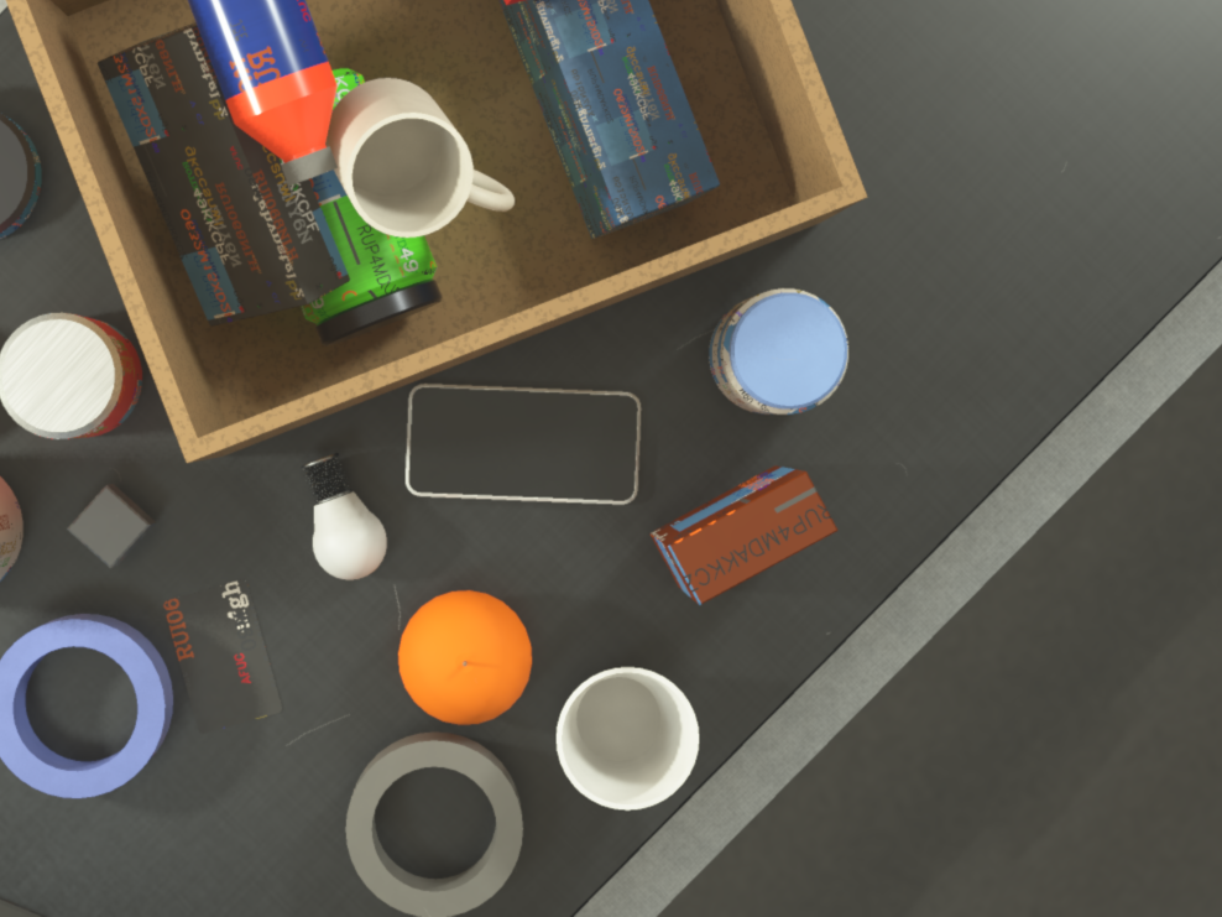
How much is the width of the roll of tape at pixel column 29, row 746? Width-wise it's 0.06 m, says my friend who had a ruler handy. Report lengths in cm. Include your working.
True span = 6.0 cm, as given
There's nothing to calculate: the width is 6.0 cm.
